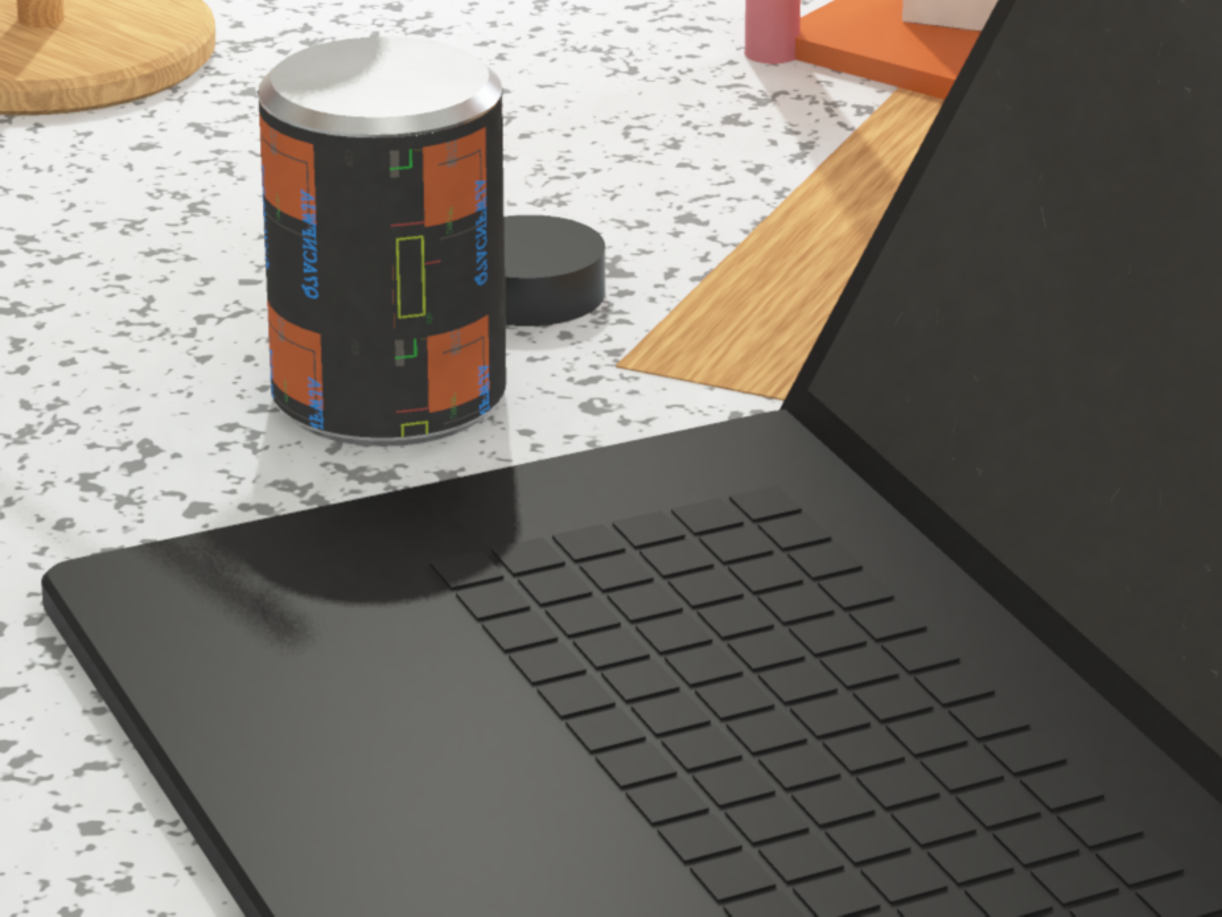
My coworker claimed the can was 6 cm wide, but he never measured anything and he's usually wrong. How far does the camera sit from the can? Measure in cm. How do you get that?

Physical span ≈ 7.3 cm
Edges: (265, 242), (504, 239)
Span in the image = sqrt((504 - 265)^2 + (242 - 239)^2) = 239 px
Focal length ≈ 3740 px
Depth = focal length * physical span / span in the image = 3740 * 7.3 / 239 = 114.2 cm
